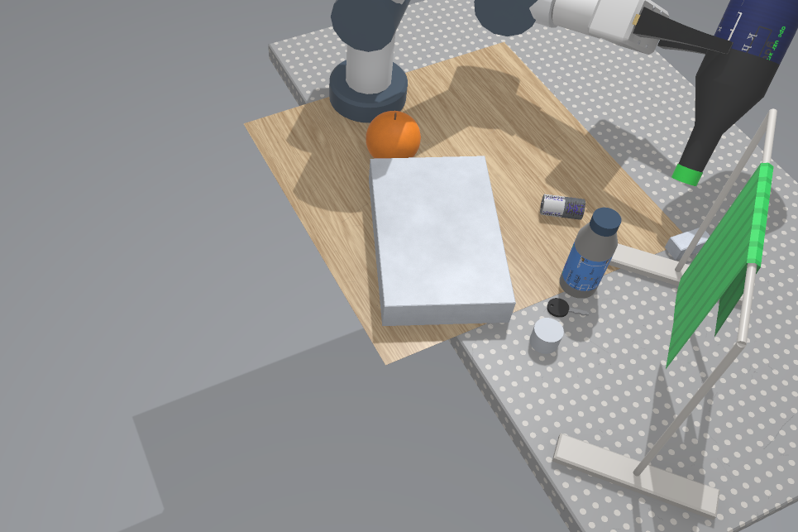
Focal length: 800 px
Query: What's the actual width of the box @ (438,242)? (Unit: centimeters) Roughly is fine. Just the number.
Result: 15
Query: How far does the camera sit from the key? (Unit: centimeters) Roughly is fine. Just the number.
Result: 93
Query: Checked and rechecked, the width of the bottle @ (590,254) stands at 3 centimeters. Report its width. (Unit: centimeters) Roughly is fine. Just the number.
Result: 3
